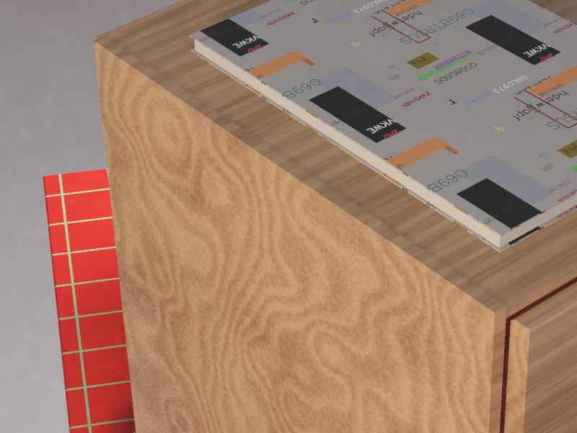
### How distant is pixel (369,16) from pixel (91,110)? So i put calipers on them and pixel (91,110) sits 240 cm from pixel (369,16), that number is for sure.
240 cm.

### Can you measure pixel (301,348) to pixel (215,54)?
13.9 cm.

